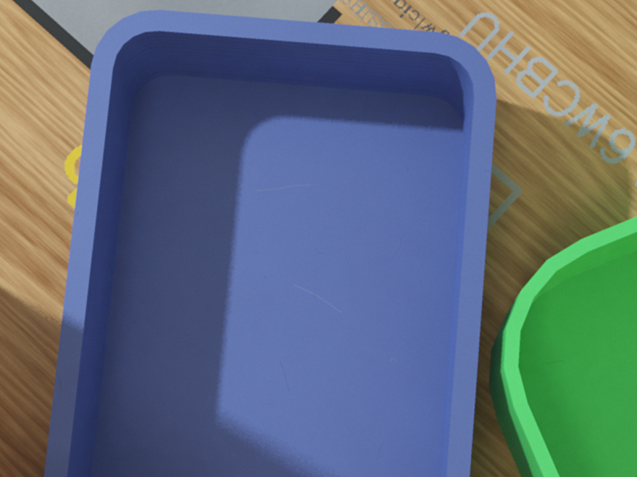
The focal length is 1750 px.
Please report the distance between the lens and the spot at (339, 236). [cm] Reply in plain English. Roughly 51.1 cm.
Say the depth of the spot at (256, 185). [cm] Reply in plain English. About 51.4 cm.
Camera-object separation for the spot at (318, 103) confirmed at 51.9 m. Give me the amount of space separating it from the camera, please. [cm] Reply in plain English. That 51.9 m doesn't fit this picture. I'd estimate 51.9 cm.
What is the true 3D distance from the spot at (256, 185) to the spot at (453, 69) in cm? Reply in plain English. Roughly 7 cm in a straight line.
